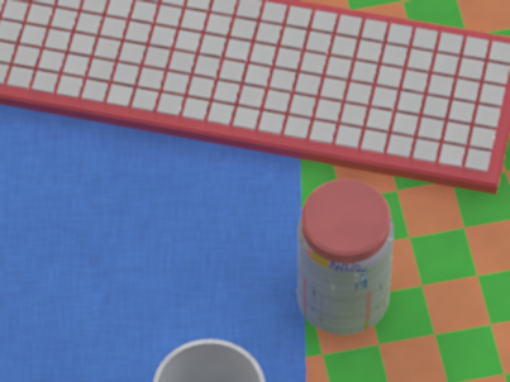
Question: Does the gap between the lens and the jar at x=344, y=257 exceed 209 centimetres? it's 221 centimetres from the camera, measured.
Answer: yes

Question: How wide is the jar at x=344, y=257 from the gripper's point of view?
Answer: 7 centimetres

